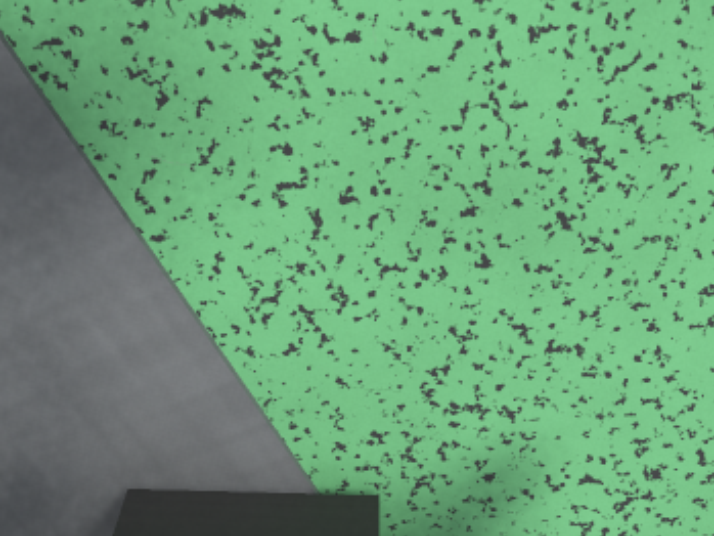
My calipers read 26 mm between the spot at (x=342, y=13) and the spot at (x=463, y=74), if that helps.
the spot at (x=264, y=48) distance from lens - 172 mm
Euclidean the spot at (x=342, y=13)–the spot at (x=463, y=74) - 26 mm
